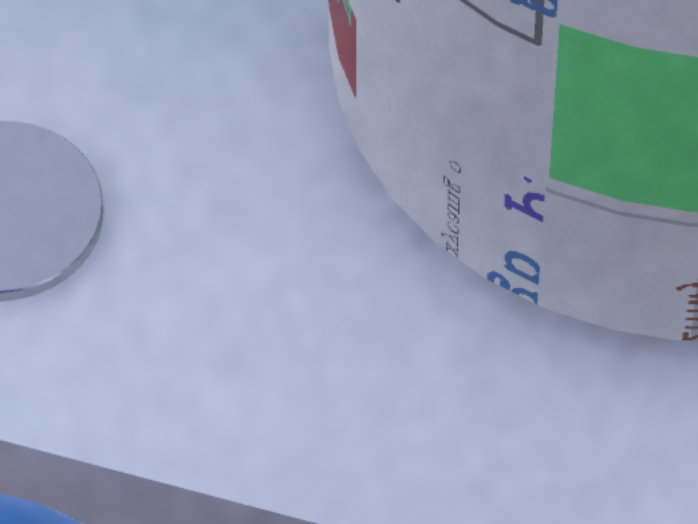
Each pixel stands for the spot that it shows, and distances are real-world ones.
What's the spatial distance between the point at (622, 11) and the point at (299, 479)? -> The 3D distance between the point at (622, 11) and the point at (299, 479) comes to 2.8 inches.
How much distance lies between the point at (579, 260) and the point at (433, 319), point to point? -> Going straight from the point at (579, 260) to the point at (433, 319) covers 0.9 inches.
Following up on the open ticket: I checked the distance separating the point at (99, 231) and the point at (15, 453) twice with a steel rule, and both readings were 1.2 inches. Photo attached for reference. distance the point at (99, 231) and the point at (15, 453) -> The Euclidean distance from the point at (99, 231) to the point at (15, 453) measures 1.2 inches.
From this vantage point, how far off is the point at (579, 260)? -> The camera is separated from the point at (579, 260) by 19.9 inches.
